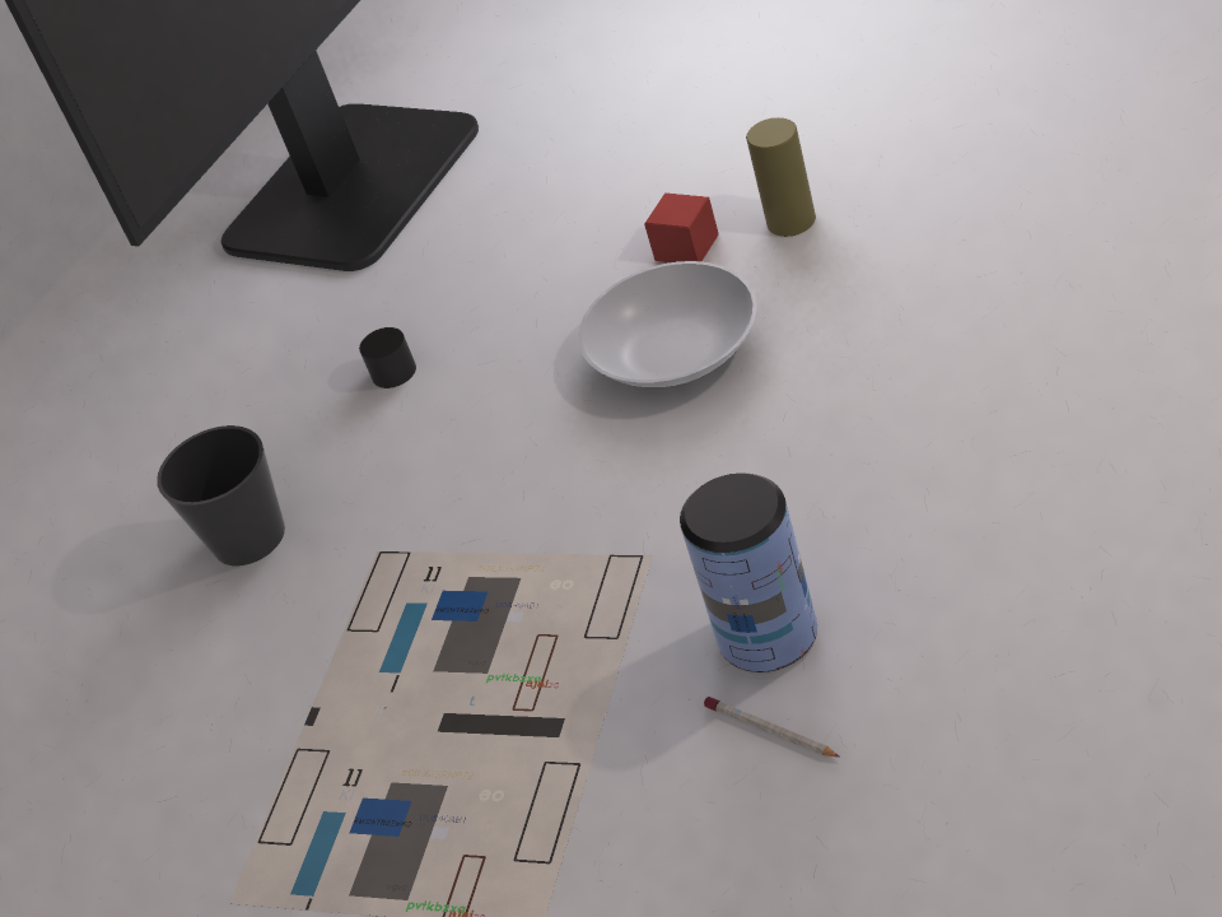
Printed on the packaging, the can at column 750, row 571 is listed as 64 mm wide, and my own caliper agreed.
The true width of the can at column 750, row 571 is 64 mm.
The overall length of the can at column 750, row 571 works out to 132 mm.
